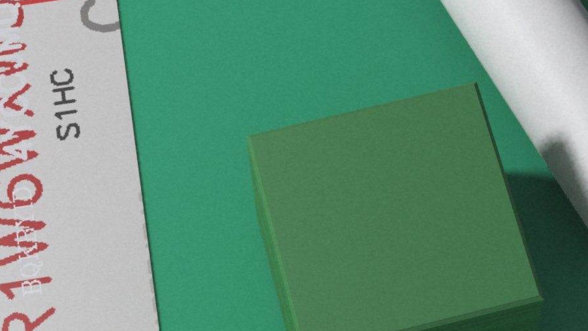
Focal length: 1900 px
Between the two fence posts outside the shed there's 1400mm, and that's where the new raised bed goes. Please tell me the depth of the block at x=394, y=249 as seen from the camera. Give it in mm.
about 353 mm
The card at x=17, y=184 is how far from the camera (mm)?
about 409 mm
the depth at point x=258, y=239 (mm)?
about 404 mm
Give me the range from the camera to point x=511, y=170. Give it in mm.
about 408 mm
